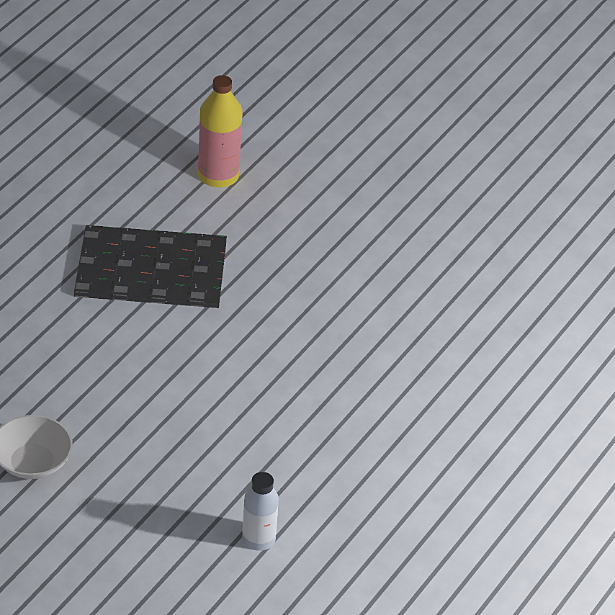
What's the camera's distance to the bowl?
Roughly 3.55 m.
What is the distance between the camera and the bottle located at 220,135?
Roughly 3.9 m.
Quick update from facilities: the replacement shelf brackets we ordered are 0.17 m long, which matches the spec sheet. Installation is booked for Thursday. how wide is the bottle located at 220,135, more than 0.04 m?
Yes.
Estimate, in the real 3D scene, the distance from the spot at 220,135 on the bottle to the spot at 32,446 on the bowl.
Roughly 0.65 m.
